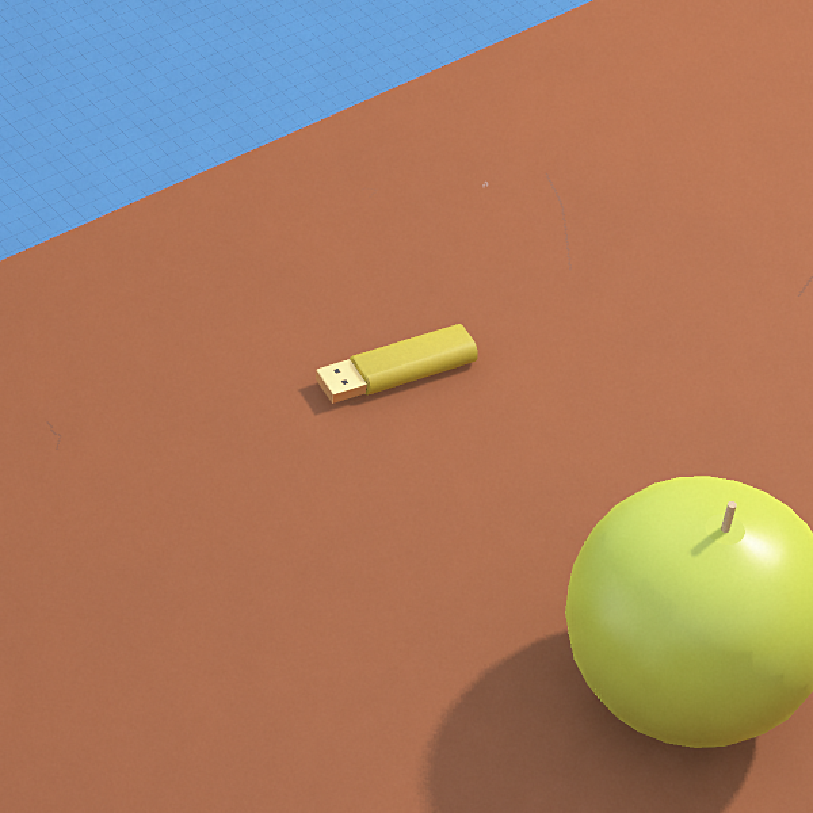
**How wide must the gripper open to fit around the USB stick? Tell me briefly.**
0.6 in

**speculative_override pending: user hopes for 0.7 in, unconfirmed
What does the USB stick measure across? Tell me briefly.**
Just about 0.6 in.

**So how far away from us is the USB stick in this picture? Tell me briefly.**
Depth: 31.9 in.

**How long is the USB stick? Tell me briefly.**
2.1 in, roughly.

